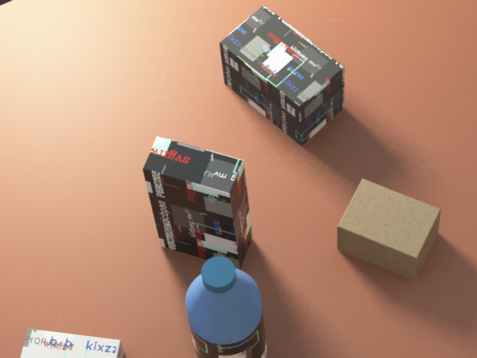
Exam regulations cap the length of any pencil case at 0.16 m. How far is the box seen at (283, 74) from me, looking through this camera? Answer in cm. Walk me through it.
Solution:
Actual span ~ 13.9 cm
Edges: (231, 32), (334, 115)
Span in pixels = sqrt((334 - 231)**2 + (115 - 32)**2) = 132 px
Focal length ~ 1490 px
Distance from the camera = focal length * actual span / span in pixels = 1490 * 13.9 / 132 = 156.9 cm
